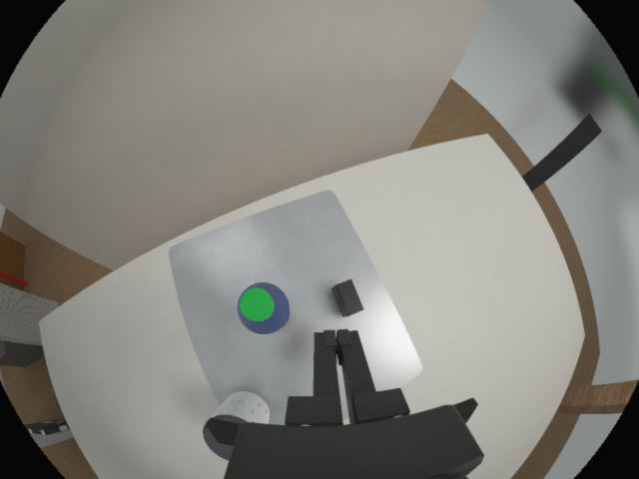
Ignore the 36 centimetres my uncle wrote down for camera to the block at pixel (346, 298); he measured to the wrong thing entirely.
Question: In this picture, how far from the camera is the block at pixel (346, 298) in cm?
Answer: Roughly 31.1 centimetres.

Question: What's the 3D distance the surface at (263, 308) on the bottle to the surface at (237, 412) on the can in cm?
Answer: Looks like 15.1 centimetres.

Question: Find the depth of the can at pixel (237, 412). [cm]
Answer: The depth is 18.6 centimetres.

